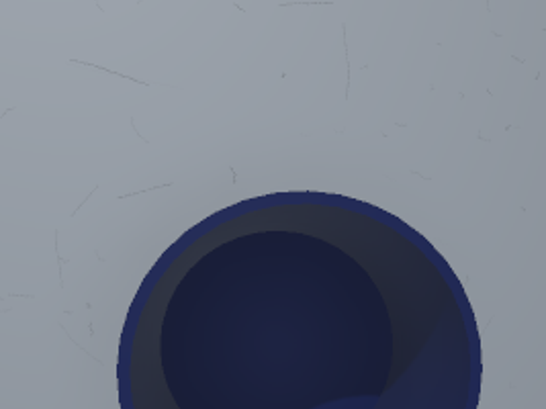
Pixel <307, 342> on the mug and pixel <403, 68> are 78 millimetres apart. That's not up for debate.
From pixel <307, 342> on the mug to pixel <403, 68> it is 78 millimetres.
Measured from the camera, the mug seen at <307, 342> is 157 millimetres away.
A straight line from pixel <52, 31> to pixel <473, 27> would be 120 millimetres long.
